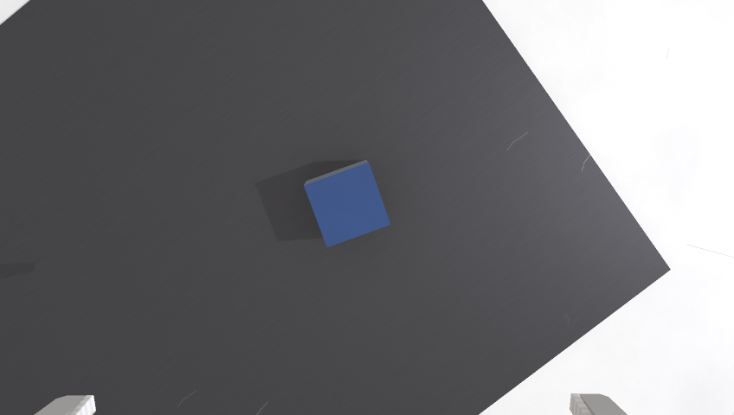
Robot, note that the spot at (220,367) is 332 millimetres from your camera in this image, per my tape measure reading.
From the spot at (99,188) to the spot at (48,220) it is 36 millimetres.
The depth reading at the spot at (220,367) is 332 millimetres.
